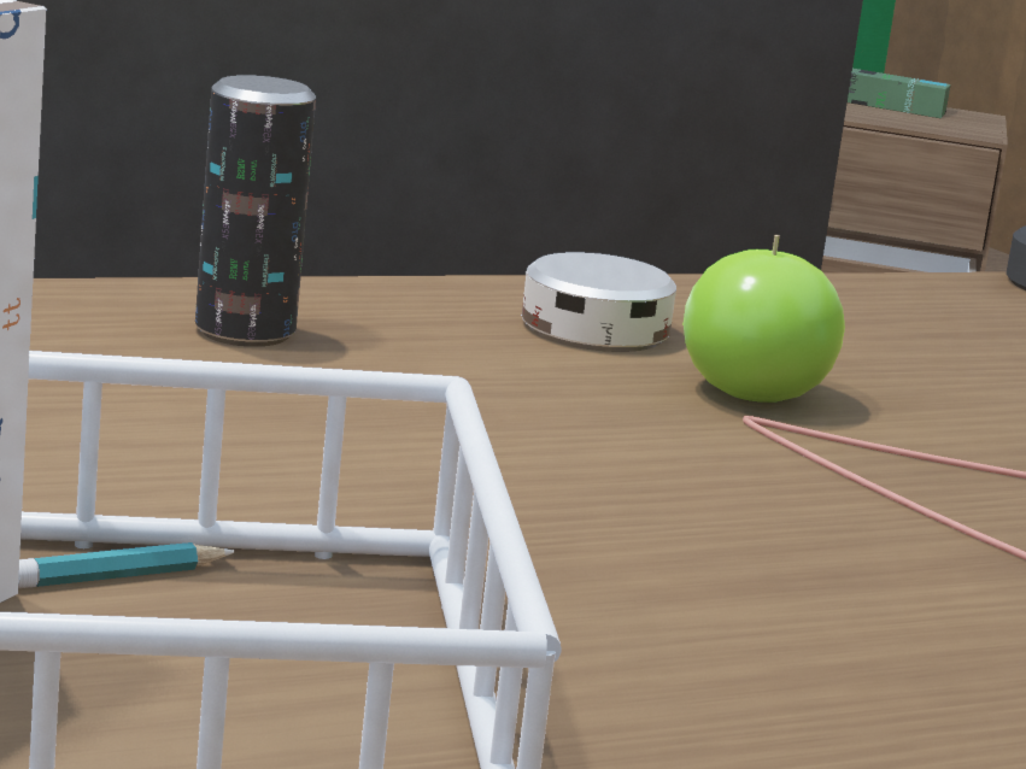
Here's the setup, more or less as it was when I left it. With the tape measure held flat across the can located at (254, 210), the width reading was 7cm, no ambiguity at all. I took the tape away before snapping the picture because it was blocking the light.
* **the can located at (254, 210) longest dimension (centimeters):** 18
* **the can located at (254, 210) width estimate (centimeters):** 7
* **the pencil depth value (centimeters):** 106
